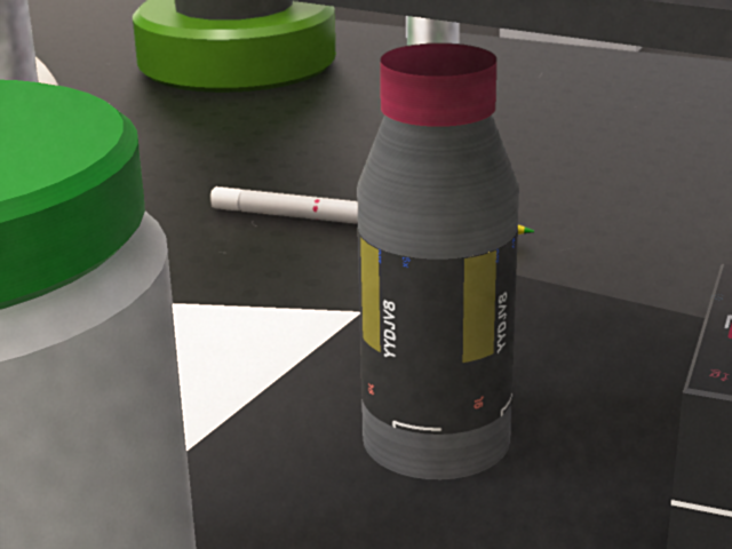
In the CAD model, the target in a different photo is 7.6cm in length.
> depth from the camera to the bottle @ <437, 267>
33cm
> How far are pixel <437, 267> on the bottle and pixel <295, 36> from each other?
39.8cm
